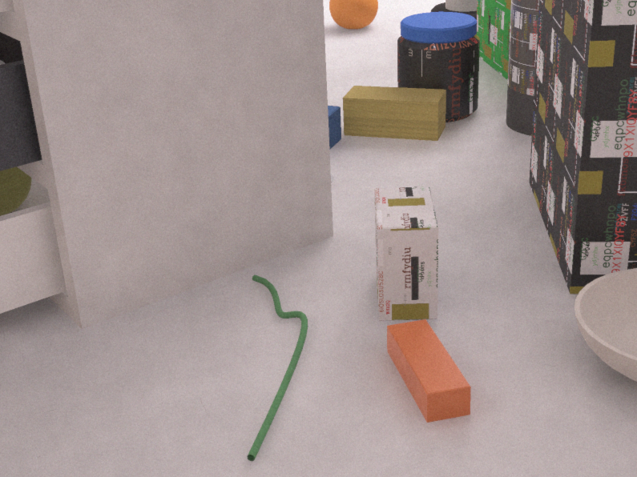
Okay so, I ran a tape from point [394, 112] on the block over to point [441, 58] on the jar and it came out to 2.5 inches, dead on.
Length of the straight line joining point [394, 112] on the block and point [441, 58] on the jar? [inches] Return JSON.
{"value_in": 2.5}

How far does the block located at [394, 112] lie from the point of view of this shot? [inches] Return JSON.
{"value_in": 31.2}

